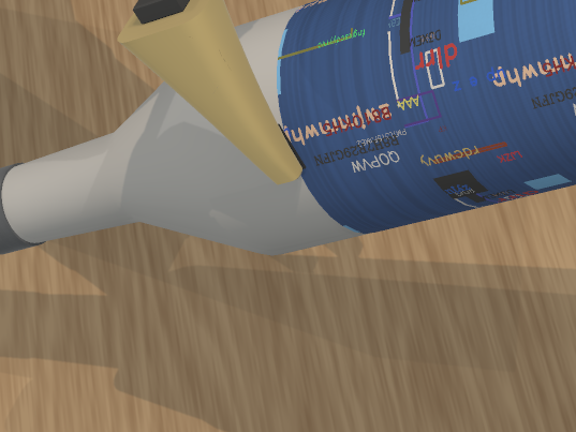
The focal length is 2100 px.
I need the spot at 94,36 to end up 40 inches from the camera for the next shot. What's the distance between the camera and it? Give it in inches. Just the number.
36.9
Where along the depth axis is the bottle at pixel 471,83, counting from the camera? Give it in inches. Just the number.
23.6
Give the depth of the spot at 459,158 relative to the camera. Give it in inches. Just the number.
24.2
